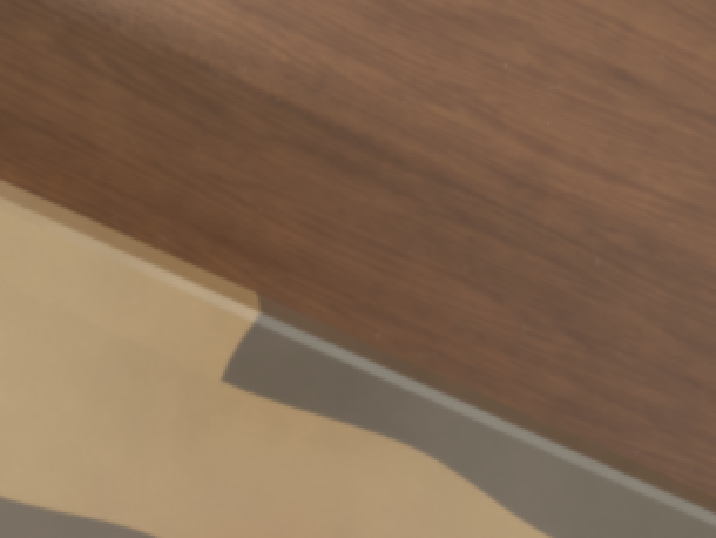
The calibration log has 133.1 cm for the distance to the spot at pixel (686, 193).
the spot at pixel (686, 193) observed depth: 133.1 cm.
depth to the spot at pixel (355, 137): 128.8 cm.
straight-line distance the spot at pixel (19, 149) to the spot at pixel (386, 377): 110.2 cm.
